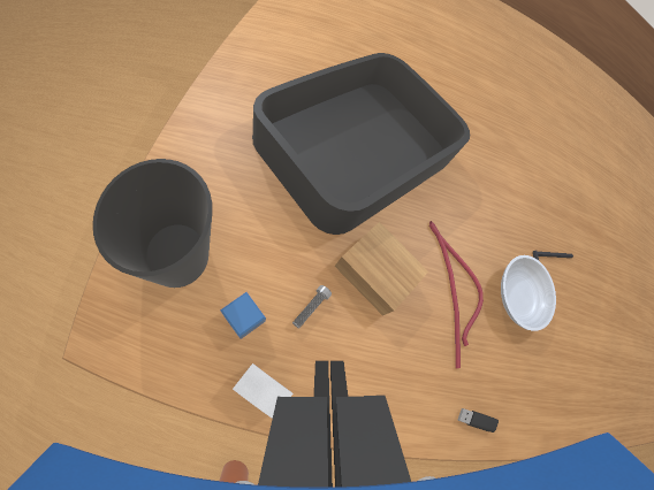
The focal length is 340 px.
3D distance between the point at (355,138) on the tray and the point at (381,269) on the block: 152 millimetres
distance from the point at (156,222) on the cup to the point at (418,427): 284 millimetres
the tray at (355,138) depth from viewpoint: 345 millimetres
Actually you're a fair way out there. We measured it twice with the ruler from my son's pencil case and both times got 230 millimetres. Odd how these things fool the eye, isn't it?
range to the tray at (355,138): 230 millimetres
